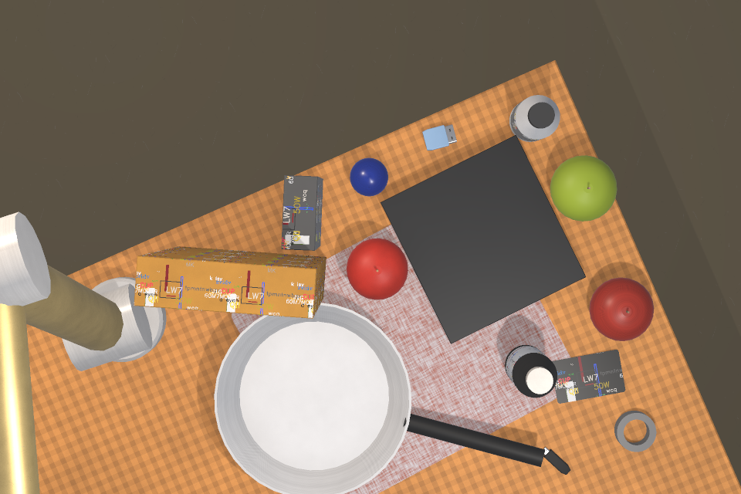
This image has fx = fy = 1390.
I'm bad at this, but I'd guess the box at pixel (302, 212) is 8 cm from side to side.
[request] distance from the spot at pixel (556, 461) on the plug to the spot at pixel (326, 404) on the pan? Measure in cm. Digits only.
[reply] 30
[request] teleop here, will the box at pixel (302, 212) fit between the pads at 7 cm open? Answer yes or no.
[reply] Yes
